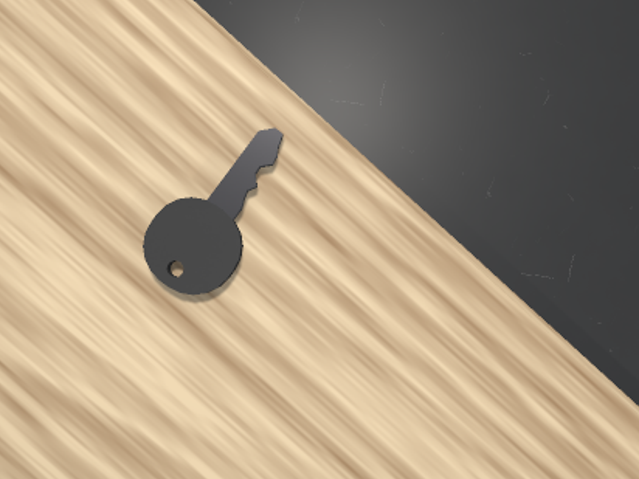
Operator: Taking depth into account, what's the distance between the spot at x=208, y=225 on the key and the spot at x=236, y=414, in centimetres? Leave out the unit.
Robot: 4.8
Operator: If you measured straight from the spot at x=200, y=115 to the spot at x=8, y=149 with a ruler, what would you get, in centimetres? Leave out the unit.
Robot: 4.8
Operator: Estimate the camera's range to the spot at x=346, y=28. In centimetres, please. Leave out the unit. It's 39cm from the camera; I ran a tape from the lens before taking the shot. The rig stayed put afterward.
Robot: 39
